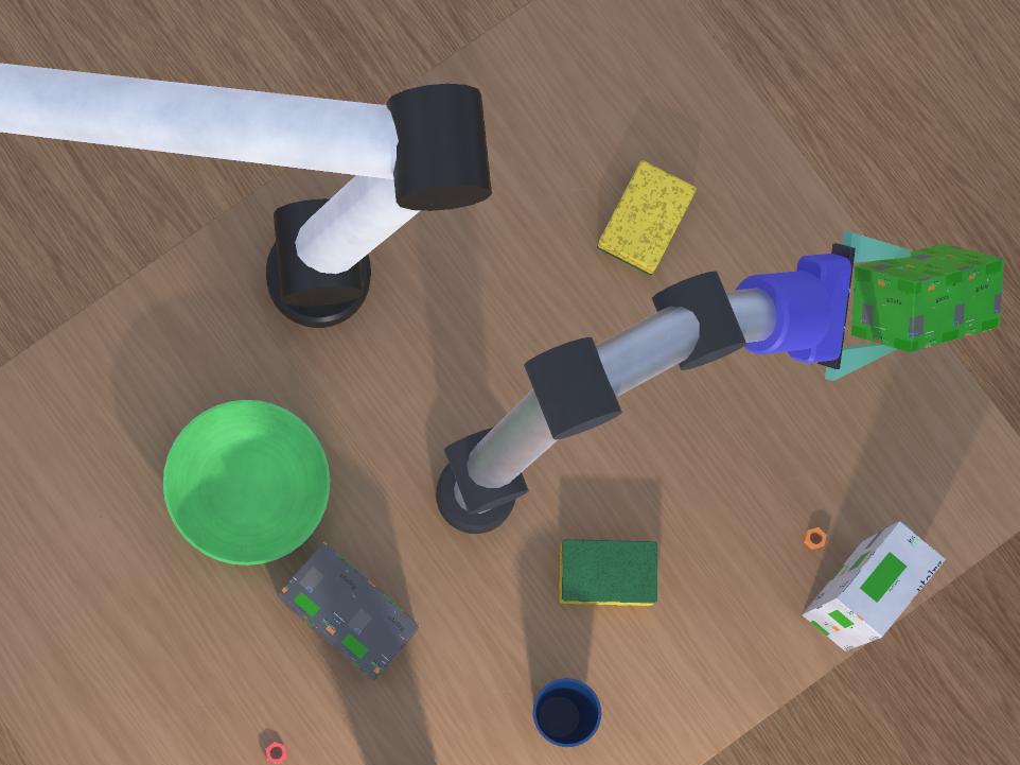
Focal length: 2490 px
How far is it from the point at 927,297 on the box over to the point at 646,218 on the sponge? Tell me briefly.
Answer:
I'd say 39 cm.
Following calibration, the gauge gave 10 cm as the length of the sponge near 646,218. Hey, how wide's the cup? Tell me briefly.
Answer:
7 cm
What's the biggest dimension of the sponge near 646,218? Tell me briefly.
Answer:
It's 10 cm long.
